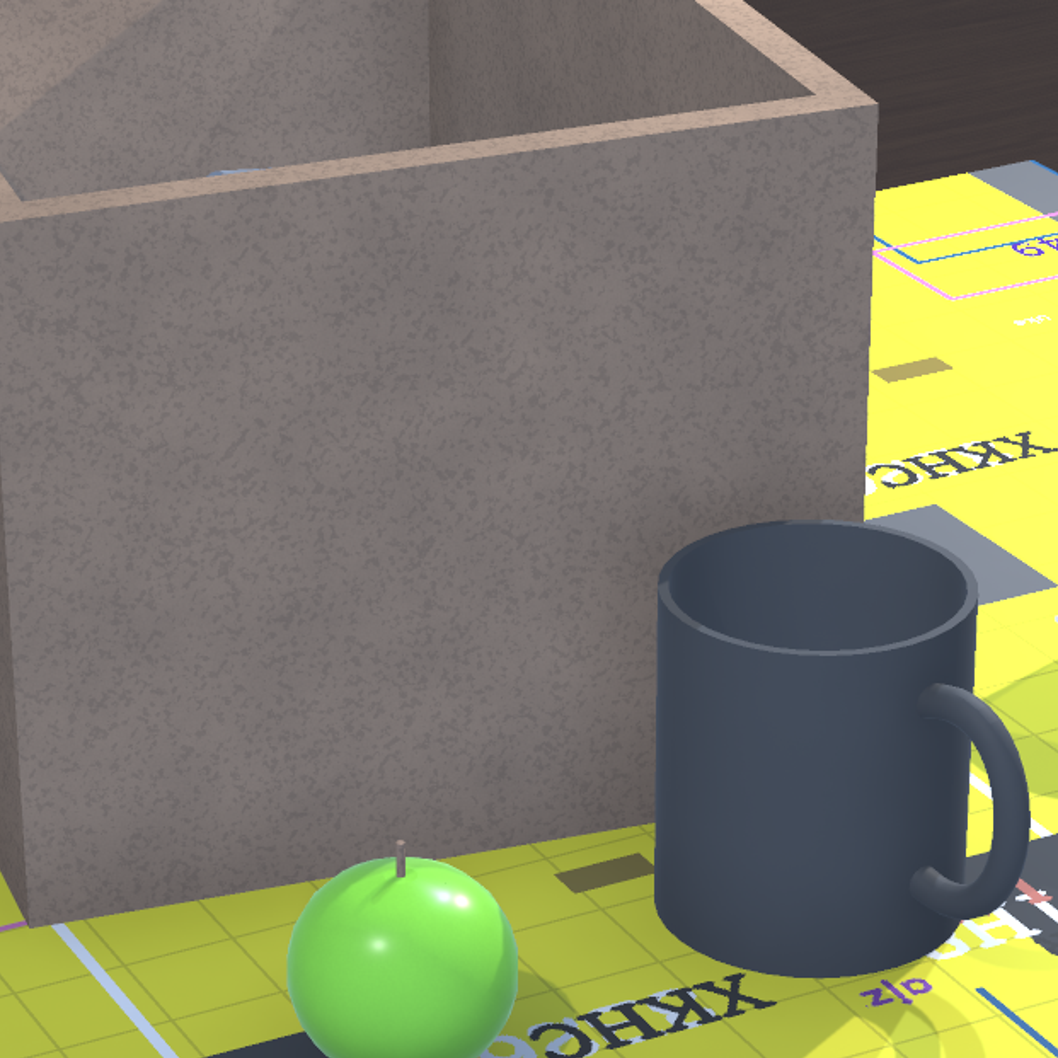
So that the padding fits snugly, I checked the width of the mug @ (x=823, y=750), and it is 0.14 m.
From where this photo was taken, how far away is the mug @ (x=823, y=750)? 1.61 m.
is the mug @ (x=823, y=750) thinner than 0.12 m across No.
